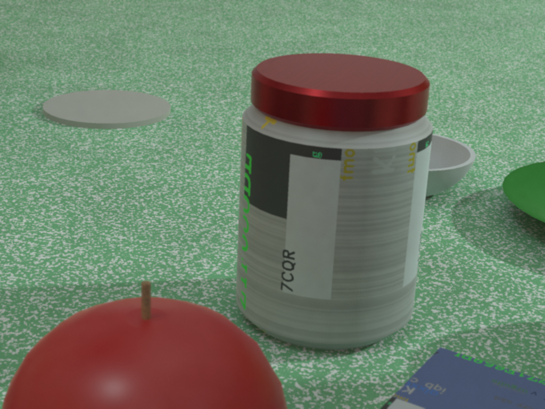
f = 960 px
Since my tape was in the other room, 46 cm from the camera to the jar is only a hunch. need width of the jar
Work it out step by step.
Depth: about 38.6 cm
Edges: (240, 196), (424, 206)
Size in the image = sqrt((424 - 240)^2 + (206 - 196)^2) = 184 px
Physical size = depth * size in the image / focal length = 38.6 * 184 / 960 = 7.4 cm
